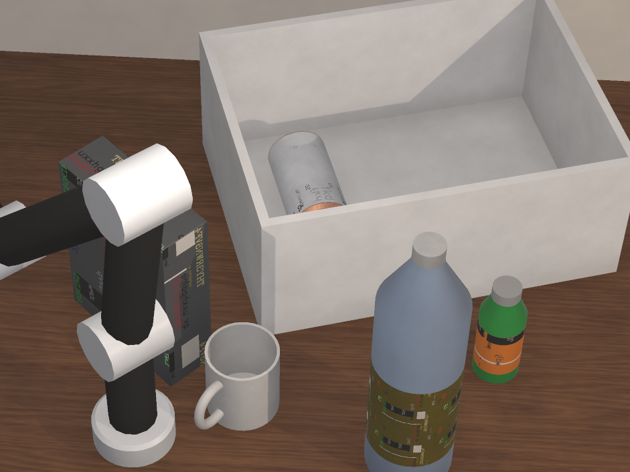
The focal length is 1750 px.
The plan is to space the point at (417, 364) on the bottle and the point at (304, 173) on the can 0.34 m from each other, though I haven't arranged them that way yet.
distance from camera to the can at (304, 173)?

About 1.92 m.

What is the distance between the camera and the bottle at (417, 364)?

1.57 m, roughly.

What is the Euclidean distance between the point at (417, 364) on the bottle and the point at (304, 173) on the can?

Somewhere around 0.4 m.

